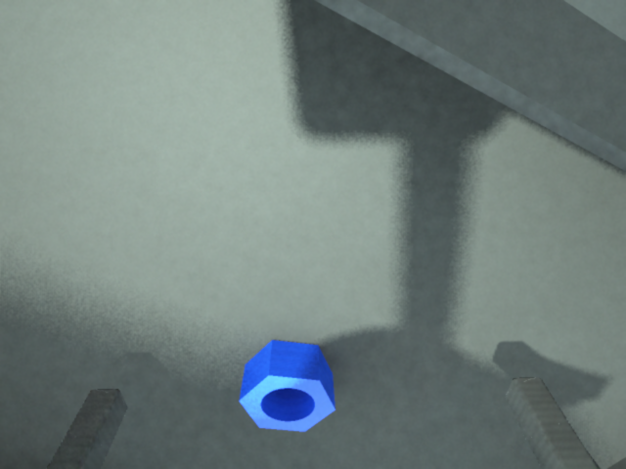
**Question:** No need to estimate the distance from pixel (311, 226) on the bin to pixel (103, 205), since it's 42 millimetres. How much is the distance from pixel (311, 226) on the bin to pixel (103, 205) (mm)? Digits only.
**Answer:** 42

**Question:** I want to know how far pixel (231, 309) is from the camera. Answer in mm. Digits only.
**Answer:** 89

